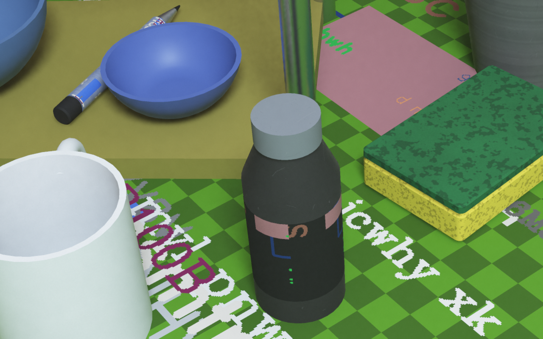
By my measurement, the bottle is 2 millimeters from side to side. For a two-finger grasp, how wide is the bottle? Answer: 2 millimeters can't be right. It looks like about 43 millimeters.
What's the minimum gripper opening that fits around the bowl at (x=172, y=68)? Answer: Approx. 79 millimeters.
